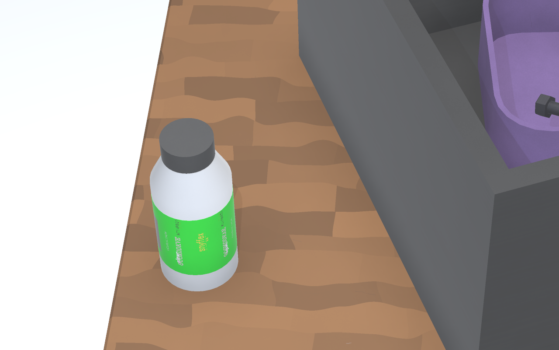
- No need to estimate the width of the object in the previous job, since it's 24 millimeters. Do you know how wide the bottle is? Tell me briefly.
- Just about 46 millimeters.
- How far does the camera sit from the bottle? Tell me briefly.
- About 865 millimeters from the camera.
